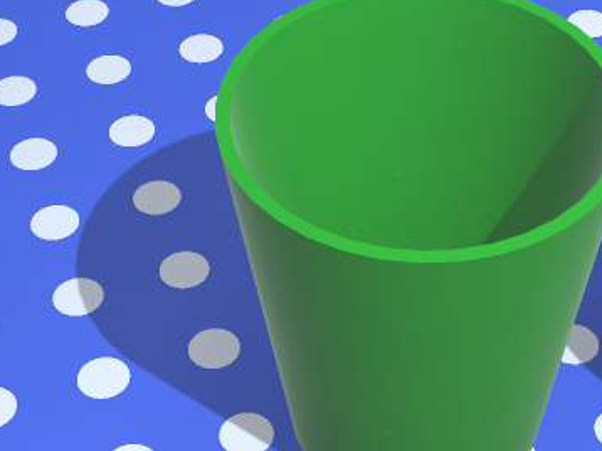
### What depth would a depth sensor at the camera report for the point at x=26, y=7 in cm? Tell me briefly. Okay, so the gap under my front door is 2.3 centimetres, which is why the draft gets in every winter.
The depth at the point at x=26, y=7 is 51.5 centimetres.

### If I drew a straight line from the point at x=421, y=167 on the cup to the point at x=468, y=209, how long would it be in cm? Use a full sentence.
The straight-line distance between the point at x=421, y=167 on the cup and the point at x=468, y=209 is 1.5 centimetres.

